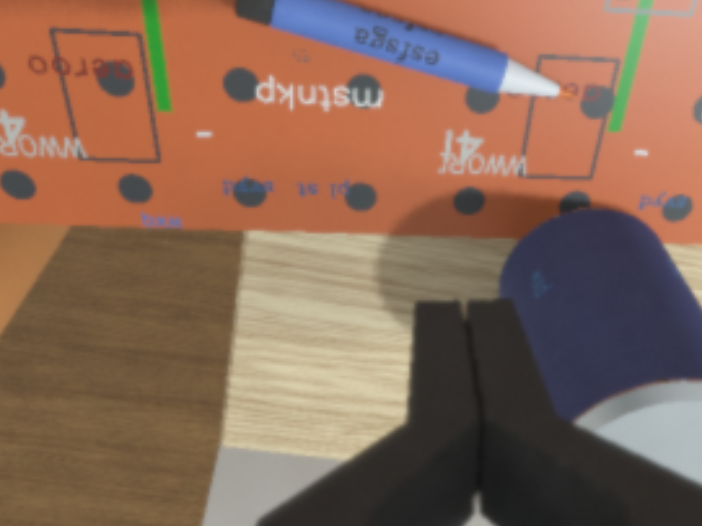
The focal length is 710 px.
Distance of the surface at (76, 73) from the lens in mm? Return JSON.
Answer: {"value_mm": 264}
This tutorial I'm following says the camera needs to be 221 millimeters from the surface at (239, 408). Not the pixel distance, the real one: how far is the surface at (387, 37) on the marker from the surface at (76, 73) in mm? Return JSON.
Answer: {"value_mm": 112}
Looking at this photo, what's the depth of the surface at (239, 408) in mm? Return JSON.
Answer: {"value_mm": 357}
